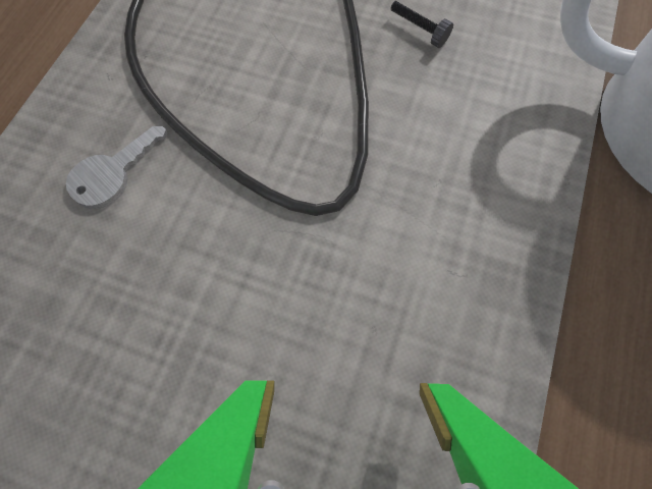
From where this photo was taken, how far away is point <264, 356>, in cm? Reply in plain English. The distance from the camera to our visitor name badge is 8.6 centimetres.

Roughly 16.6 centimetres.

